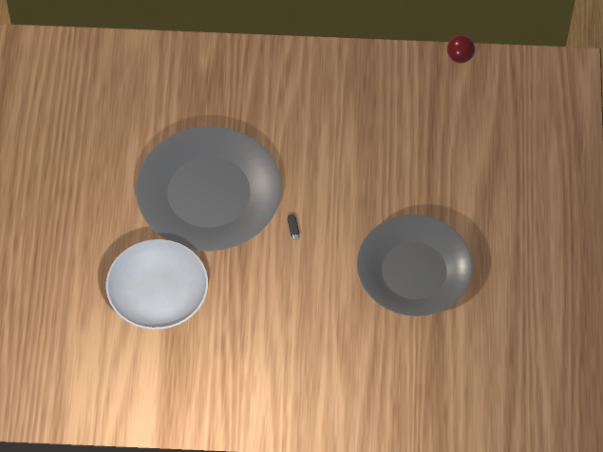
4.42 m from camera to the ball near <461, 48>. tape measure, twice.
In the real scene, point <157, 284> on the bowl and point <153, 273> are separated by 0.03 m, point to point.
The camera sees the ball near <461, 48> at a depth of 4.42 m.
